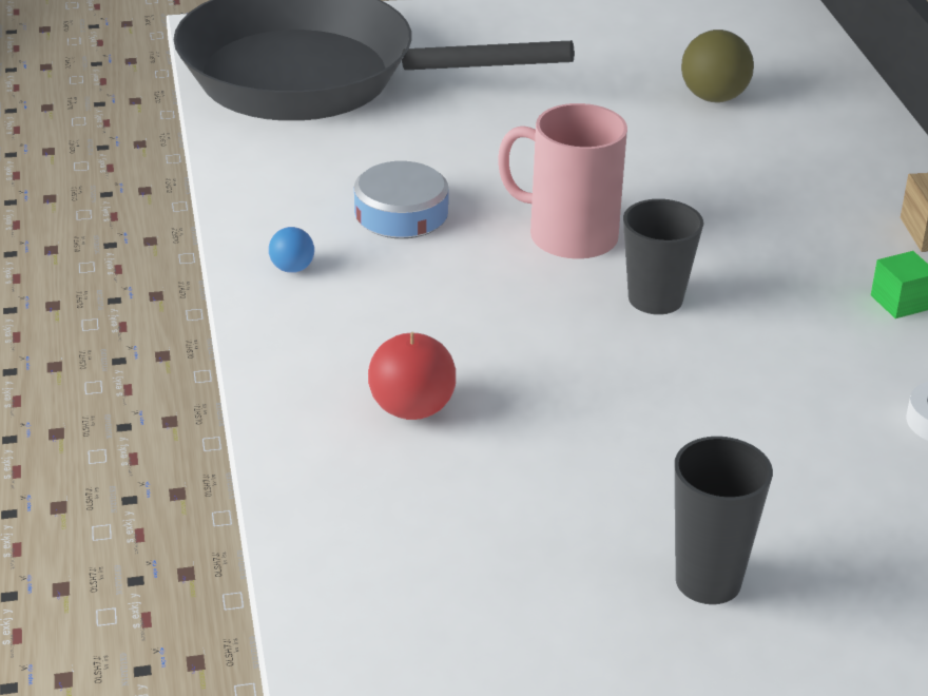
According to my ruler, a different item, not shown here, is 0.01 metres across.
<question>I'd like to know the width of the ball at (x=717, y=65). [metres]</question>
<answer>0.07</answer>
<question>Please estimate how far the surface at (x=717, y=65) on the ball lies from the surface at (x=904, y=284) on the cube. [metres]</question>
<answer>0.37</answer>
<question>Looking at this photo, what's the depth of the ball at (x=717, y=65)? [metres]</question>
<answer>1.82</answer>
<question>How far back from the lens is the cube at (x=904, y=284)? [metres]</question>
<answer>1.54</answer>
